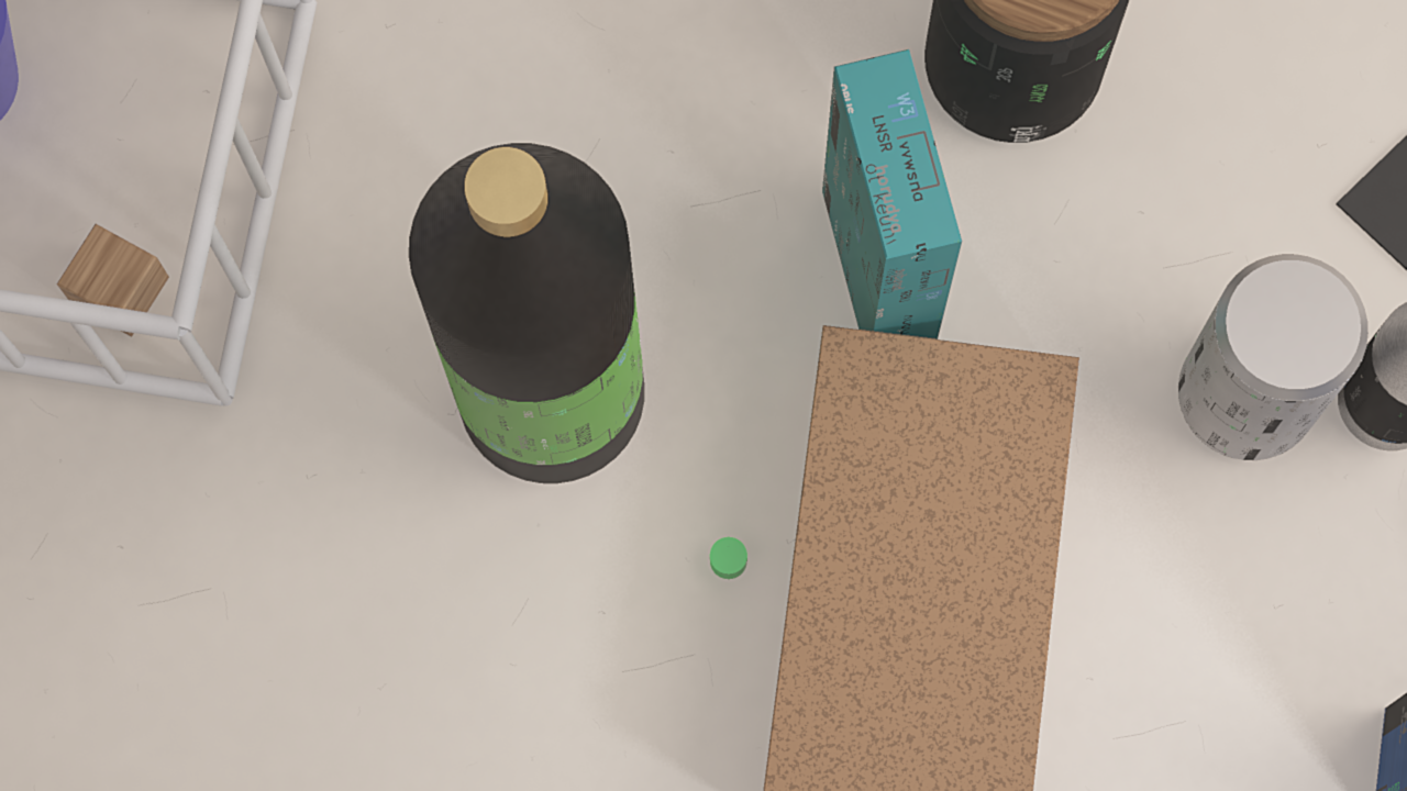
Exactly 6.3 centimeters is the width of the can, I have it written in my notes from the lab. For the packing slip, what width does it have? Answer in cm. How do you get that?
Actual size = 6.3 cm (as stated)
So the width is 6.3 cm.
